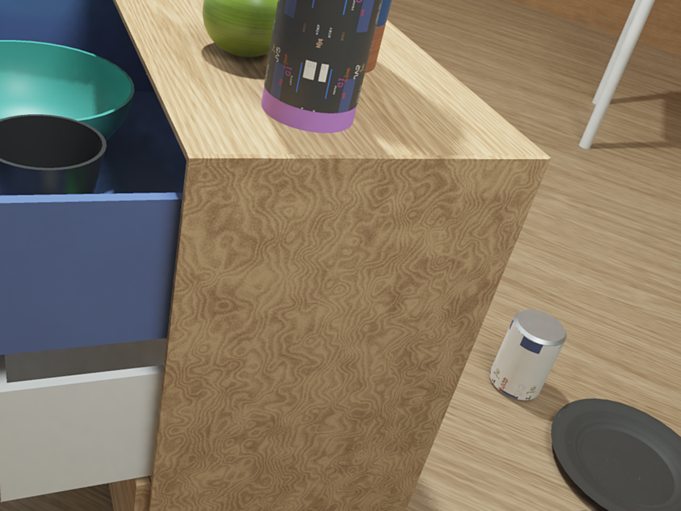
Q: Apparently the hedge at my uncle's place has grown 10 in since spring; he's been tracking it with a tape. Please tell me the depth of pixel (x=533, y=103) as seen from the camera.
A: 81.9 in
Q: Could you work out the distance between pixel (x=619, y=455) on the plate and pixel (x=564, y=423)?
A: 3.1 in
